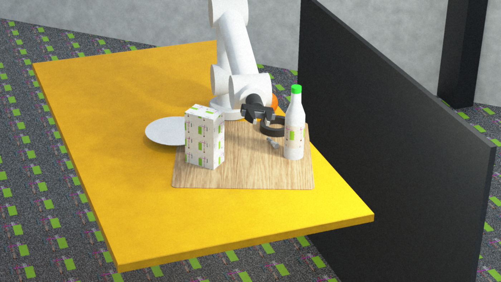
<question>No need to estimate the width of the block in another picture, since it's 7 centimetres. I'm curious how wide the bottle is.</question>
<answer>approx. 6 centimetres</answer>
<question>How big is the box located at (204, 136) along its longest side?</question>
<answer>approx. 18 centimetres</answer>
